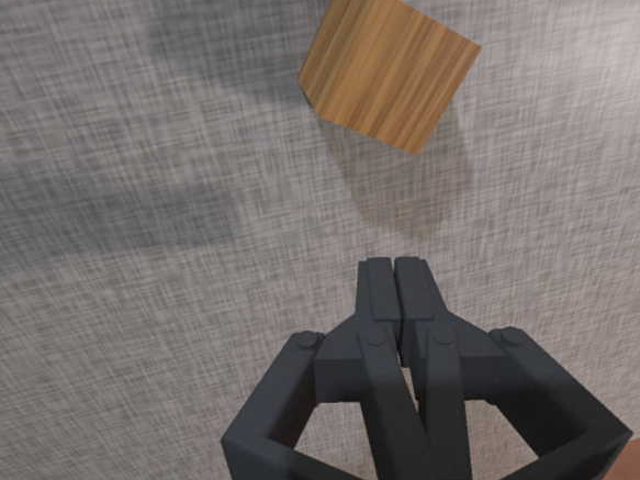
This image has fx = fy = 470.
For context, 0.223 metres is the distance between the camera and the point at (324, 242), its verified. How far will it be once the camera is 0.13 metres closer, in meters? 0.093 metres
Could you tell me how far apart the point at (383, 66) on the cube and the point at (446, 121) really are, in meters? 0.07 metres
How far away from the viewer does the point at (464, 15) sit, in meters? 0.175 metres
